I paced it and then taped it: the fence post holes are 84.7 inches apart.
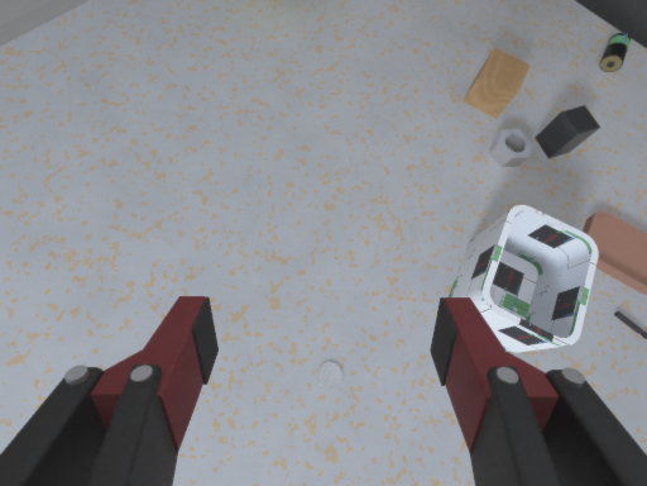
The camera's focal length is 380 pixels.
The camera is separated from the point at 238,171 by 16.2 inches.
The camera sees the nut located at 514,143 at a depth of 17.8 inches.
